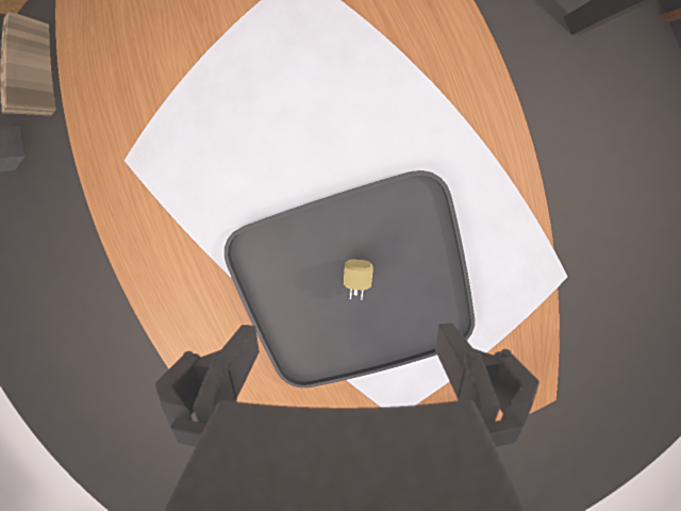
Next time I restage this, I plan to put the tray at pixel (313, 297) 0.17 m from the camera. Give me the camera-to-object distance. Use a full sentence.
Seen from the camera, the tray at pixel (313, 297) lies at a depth of 0.366 m.

